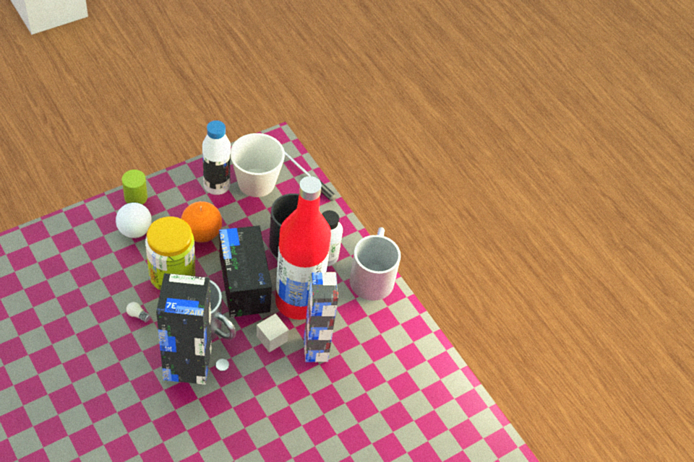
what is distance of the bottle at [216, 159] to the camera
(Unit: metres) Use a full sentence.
In camera coordinates, the bottle at [216, 159] has a depth of 1.7 metres.
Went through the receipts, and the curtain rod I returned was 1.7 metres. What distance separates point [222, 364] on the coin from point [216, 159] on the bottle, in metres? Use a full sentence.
The 3D distance between point [222, 364] on the coin and point [216, 159] on the bottle comes to 0.3 metres.
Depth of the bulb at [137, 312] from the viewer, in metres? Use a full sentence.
The bulb at [137, 312] has a depth from the camera of 1.6 metres.
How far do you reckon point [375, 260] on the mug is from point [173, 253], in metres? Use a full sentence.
The Euclidean distance from point [375, 260] on the mug to point [173, 253] measures 0.3 metres.
